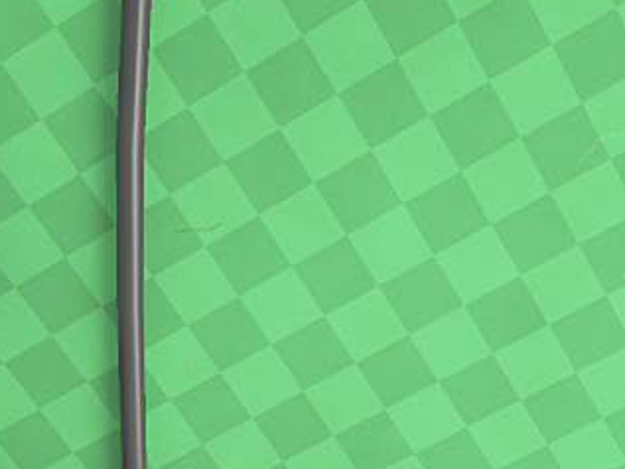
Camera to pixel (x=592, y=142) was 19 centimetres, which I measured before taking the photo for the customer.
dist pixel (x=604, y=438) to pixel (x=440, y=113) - 8 centimetres
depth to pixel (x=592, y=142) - 19 centimetres
